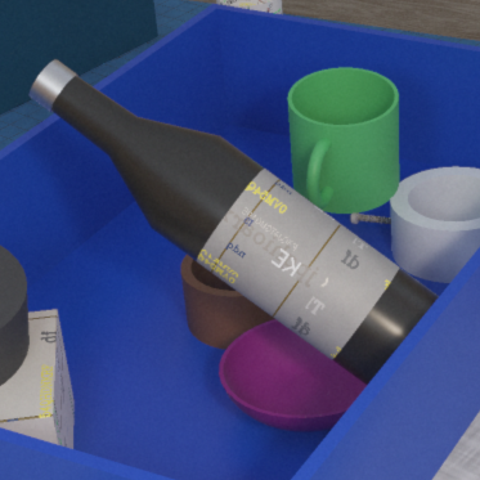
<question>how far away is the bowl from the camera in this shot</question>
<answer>roughly 109.5 cm</answer>
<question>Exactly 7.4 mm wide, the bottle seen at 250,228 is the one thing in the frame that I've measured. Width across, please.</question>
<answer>Roughly 7.4 cm. The 7.4 mm figure must have the wrong number or unit.</answer>
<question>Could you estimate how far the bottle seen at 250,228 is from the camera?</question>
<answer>roughly 97 cm</answer>
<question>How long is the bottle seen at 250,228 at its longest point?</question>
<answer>roughly 29 cm</answer>
